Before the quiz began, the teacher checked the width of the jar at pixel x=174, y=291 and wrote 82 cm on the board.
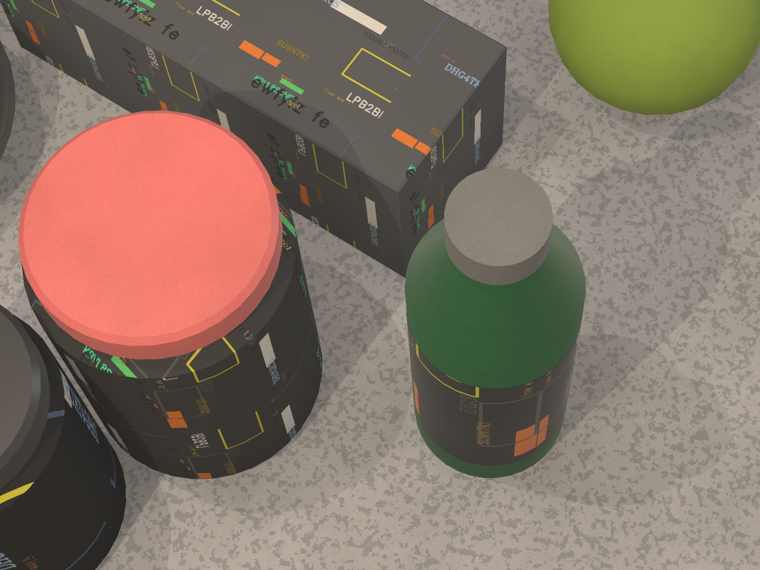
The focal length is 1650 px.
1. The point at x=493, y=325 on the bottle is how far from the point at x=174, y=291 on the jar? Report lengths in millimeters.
93 mm.
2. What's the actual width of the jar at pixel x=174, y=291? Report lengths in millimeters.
82 cm can't be right. It looks like about 82 mm.
